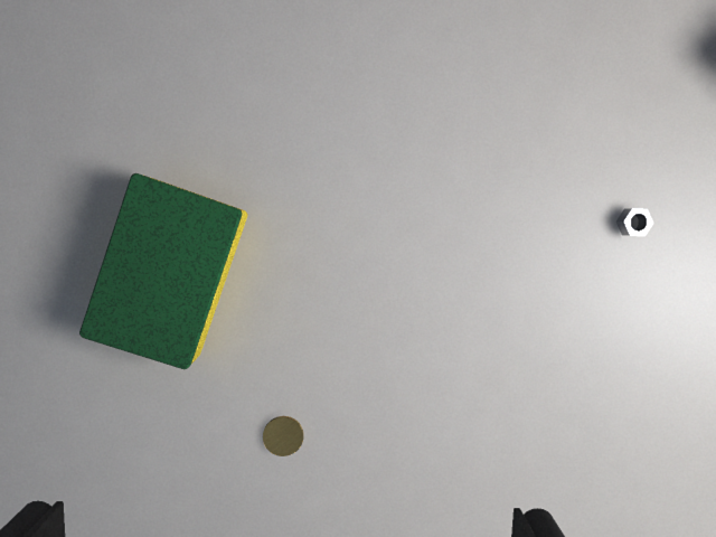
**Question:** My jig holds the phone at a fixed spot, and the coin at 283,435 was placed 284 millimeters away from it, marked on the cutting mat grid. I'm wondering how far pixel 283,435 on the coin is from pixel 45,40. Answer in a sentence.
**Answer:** Between pixel 283,435 on the coin and pixel 45,40, the distance is 242 millimeters.

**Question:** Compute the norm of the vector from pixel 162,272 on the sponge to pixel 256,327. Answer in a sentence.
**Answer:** In the real scene, pixel 162,272 on the sponge and pixel 256,327 are separated by 60 millimeters, point to point.

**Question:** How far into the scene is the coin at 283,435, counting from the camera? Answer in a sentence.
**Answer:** The z-distance from the camera to the coin at 283,435 is 284 millimeters.

